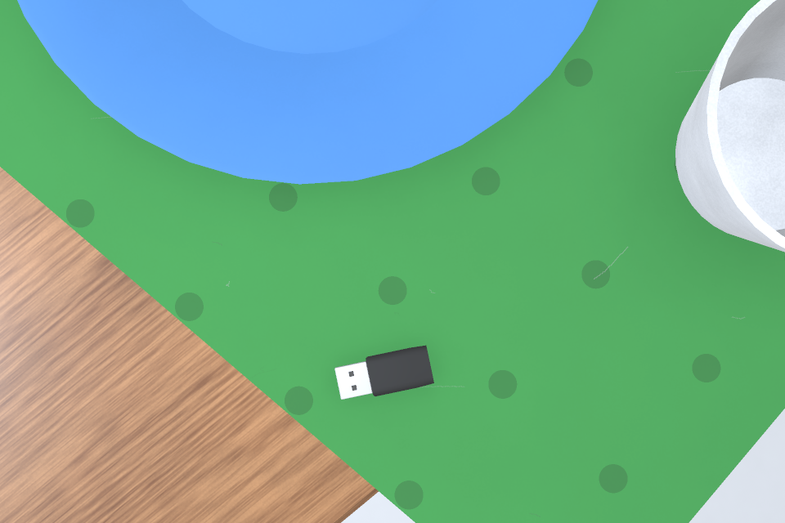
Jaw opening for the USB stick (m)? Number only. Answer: 0.015
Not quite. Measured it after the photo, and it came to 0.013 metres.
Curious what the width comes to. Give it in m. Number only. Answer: 0.013
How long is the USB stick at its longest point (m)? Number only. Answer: 0.031
